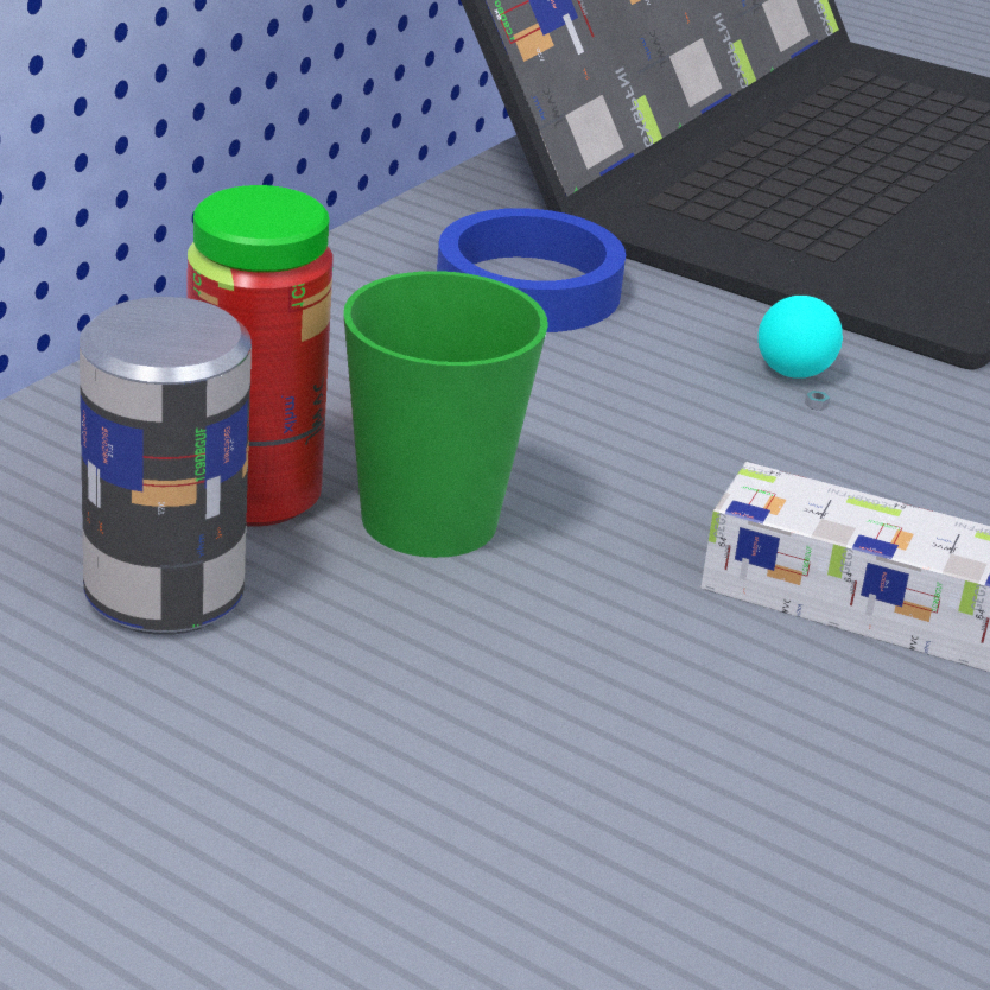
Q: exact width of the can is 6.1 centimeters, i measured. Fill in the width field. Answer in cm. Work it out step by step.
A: Actual size ≈ 6.1 cm, as given
Answer: 6.1 cm
